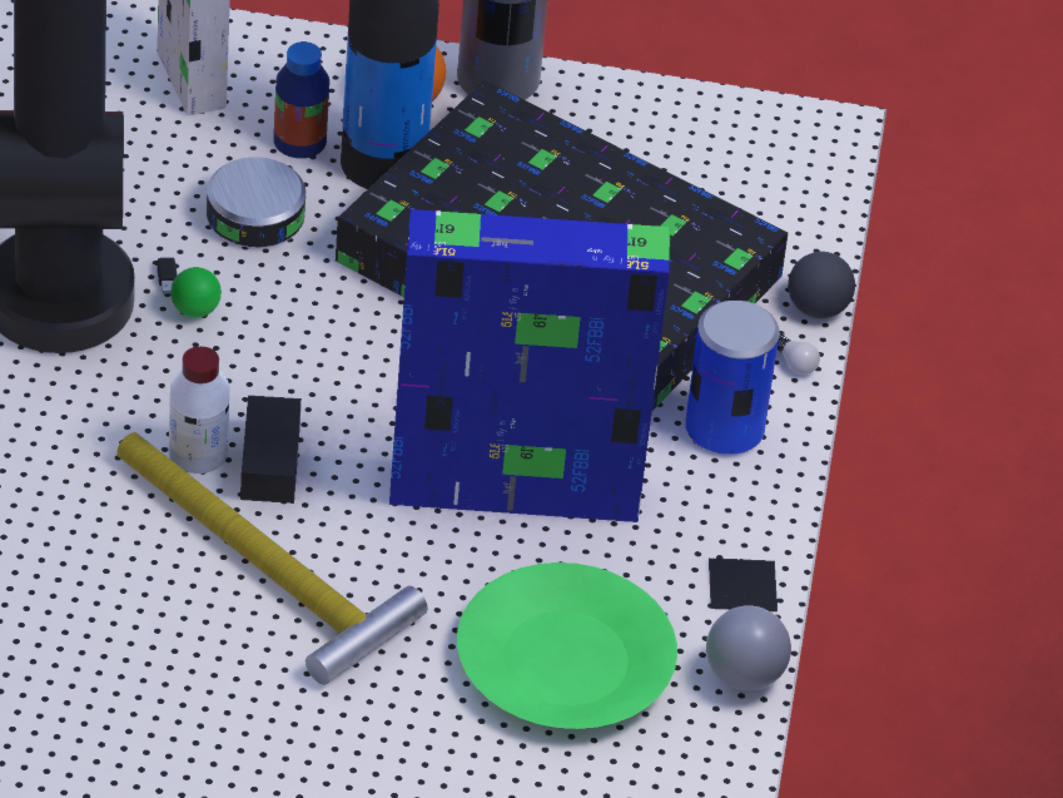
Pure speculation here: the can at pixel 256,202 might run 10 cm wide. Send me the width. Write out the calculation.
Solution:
Depth ≈ 418.2 cm
Edge pixels: (207, 202), (304, 202)
Size in pixels = 304 − 207 = 97 px
Focal length ≈ 4890 px
True size = depth × size in pixels / focal length = 418.2 × 97 / 4890 = 8.3 cm
